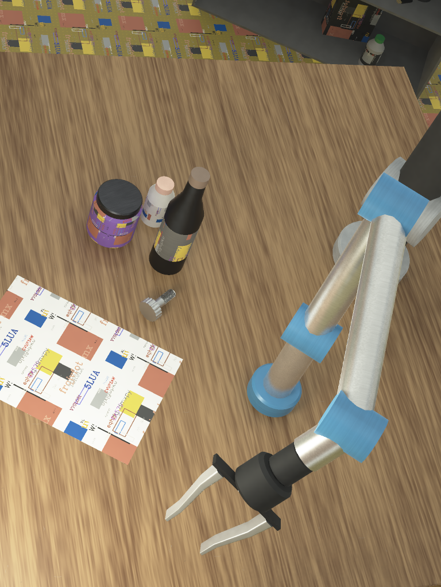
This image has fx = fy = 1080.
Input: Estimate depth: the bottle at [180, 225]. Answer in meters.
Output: 1.7 metres.
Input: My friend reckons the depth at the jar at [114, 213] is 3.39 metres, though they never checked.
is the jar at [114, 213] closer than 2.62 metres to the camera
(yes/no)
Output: Yes.
